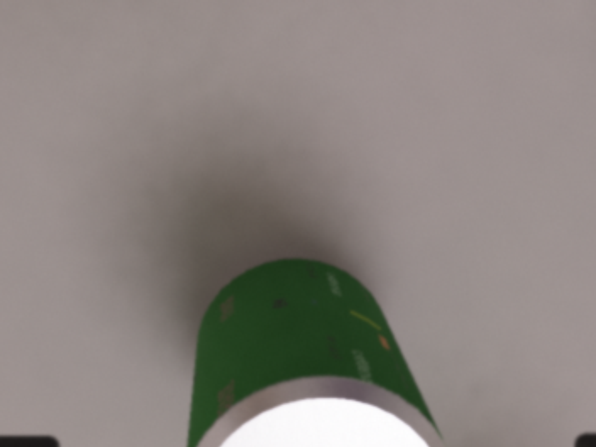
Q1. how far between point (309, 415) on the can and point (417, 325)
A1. Close to 12.3 cm.

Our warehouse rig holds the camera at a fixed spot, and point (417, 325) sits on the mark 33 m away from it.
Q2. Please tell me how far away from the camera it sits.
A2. 33 m can't be right. It looks like about 33.3 cm.

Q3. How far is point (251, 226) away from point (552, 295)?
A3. I get 11.9 cm.

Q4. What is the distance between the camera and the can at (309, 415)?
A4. Looks like 21.8 cm.

